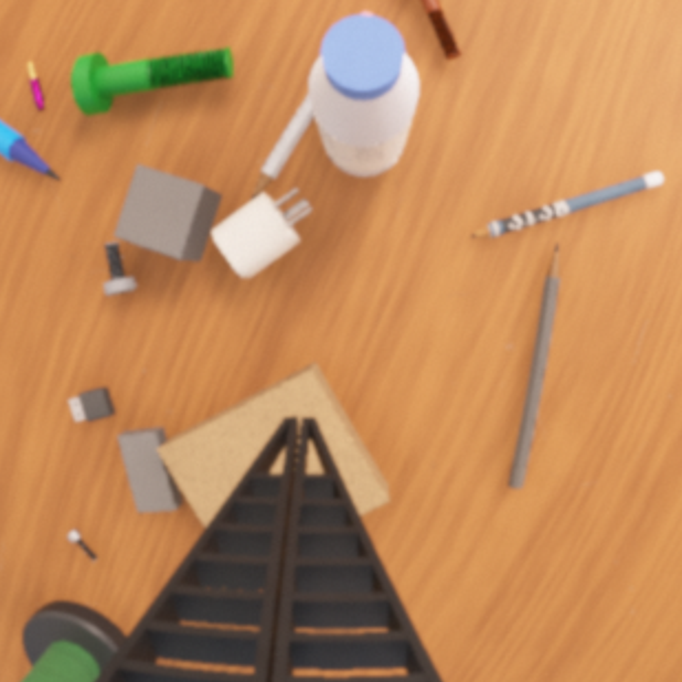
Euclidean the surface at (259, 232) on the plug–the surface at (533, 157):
0.166 m
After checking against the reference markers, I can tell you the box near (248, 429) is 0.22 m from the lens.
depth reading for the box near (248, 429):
0.22 m
